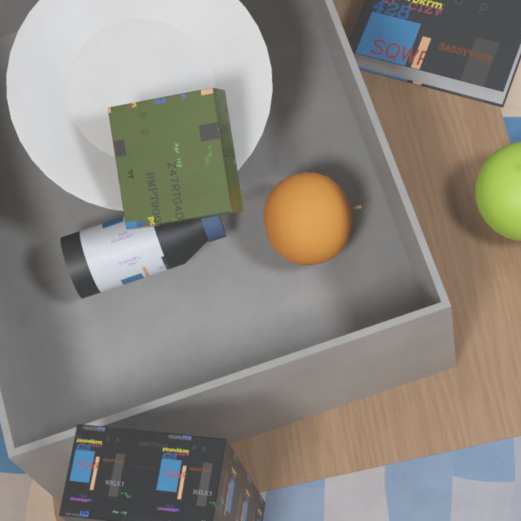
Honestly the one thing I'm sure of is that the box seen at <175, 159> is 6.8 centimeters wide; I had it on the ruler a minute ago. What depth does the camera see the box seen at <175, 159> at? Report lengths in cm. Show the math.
Physical size ≈ 6.8 cm, as given
Endpoints: (116, 167), (234, 149)
Apparent size = √((234 - 116)² + (167 - 149)²) = 119 px
Focal length ≈ 1470 px
Distance from the camera = focal length × physical size / apparent size = 1470 × 6.8 / 119 = 84.0 cm
